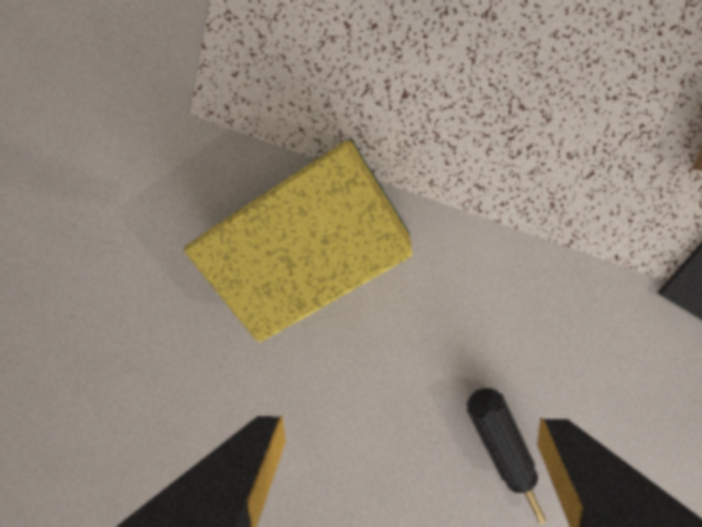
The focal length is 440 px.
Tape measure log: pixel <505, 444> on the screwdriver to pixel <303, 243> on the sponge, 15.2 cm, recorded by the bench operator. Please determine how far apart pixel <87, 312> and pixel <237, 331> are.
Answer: 8.1 cm
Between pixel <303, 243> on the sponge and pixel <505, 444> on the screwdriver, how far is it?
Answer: 15.2 cm
